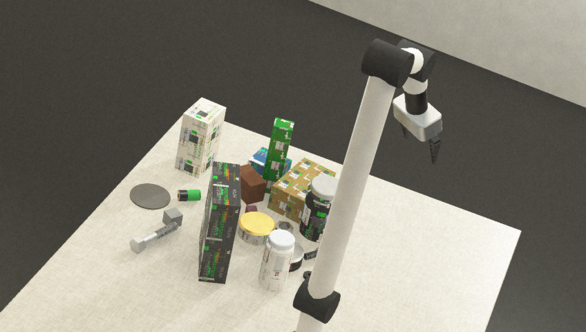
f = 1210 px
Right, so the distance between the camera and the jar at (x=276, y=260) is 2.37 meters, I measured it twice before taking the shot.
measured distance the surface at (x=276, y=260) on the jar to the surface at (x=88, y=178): 1.6 meters
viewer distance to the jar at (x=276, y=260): 2.37 meters
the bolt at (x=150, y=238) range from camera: 2.45 meters
